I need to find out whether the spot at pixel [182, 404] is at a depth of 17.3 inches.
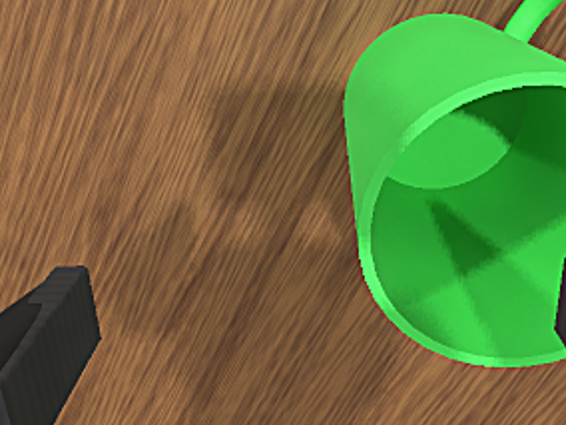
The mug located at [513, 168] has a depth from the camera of 8.7 inches.
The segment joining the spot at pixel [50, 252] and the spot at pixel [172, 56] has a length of 4.7 inches.
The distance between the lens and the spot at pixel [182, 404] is 12.6 inches.
